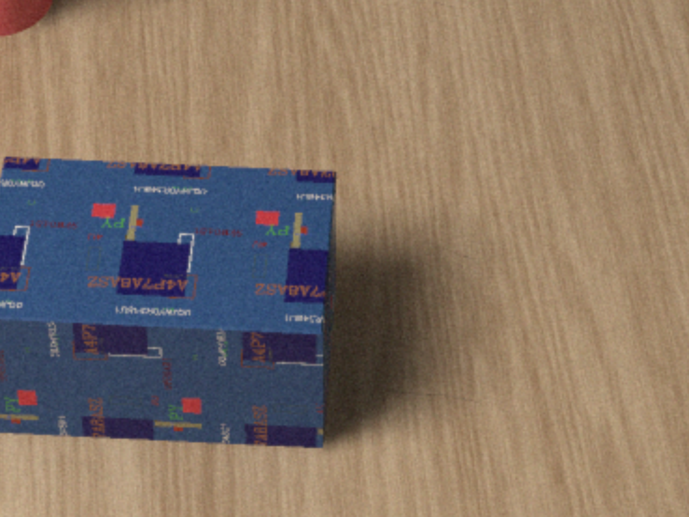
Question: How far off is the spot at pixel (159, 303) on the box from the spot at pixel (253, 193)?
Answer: It's about 0.059 meters.

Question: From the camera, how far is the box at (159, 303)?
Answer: 0.931 meters, roughly.

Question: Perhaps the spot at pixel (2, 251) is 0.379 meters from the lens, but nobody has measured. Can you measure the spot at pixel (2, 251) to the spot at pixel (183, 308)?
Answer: They're about 0.067 meters apart.

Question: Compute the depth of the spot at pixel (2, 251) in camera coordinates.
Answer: 0.946 meters.

